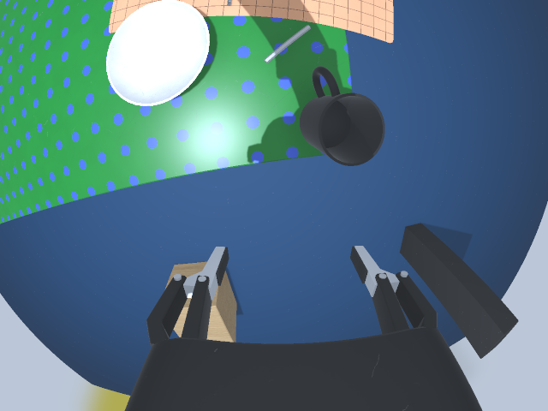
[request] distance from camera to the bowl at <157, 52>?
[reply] About 21.9 cm from the camera.
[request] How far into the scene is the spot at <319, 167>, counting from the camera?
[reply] I'd say 106.6 cm.
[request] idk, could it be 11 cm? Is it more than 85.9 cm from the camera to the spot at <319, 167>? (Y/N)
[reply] Y
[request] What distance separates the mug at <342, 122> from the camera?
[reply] Around 28.8 cm.
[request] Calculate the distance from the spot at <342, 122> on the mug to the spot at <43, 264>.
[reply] The distance is about 239.8 cm.
